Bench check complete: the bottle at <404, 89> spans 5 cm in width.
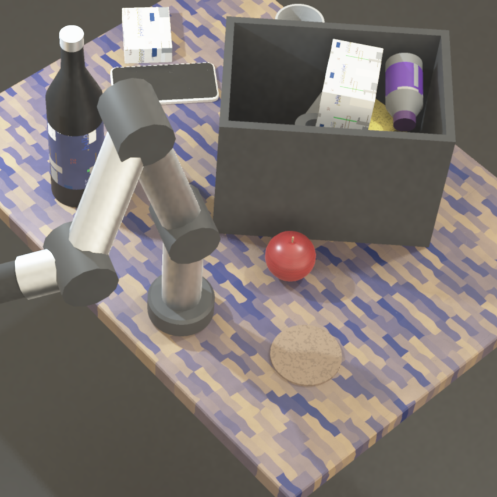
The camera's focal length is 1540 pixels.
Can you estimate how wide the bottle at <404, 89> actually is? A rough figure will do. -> 5 cm
